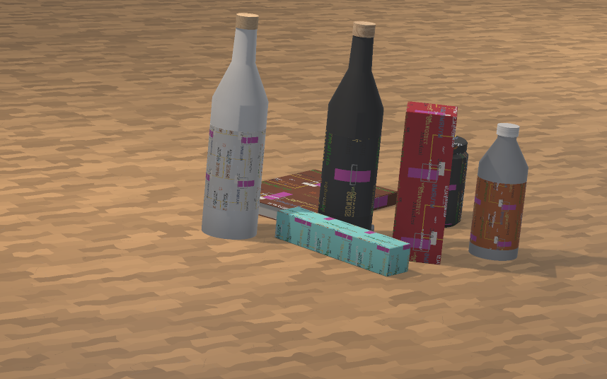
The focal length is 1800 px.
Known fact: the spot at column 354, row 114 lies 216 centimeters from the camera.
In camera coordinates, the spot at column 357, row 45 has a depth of 216 centimeters.
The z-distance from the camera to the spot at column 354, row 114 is 216 centimeters.
